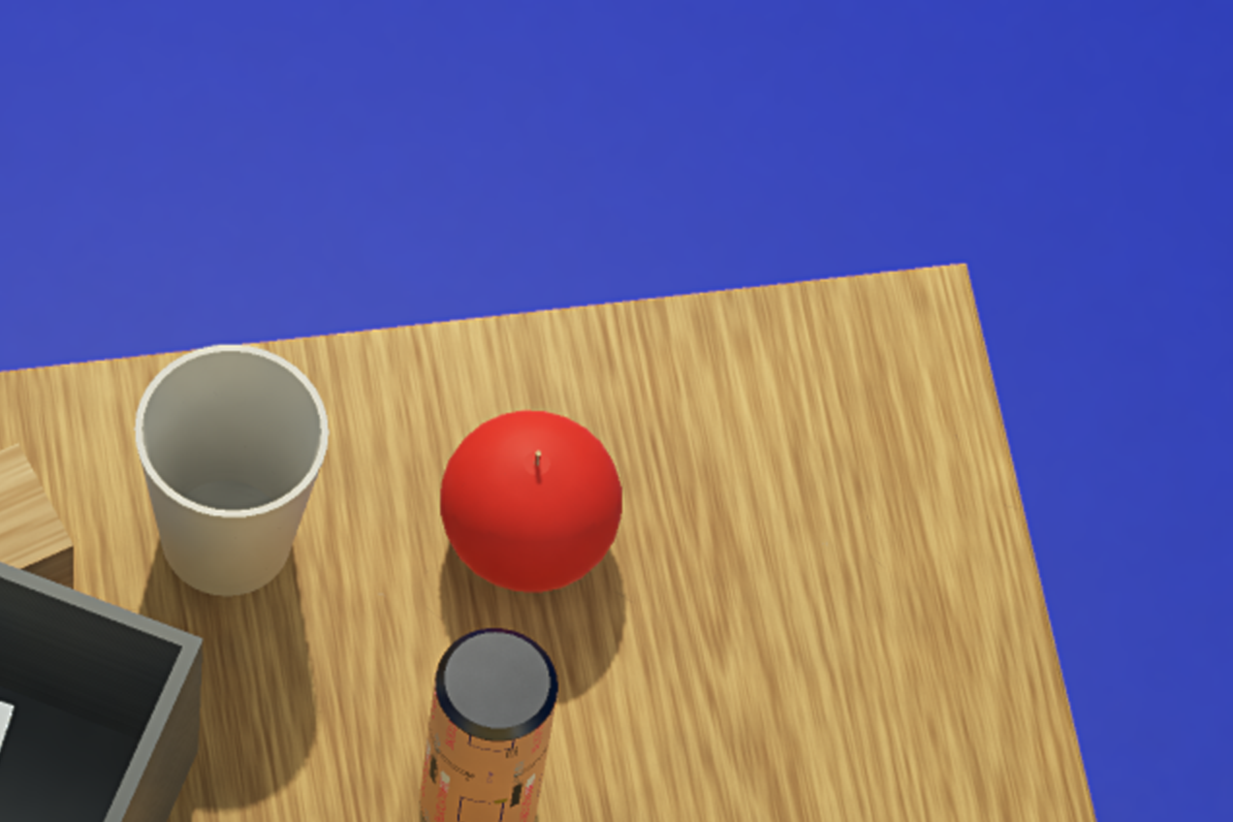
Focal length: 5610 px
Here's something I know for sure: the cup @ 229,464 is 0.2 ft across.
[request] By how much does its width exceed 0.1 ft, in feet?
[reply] 0.1
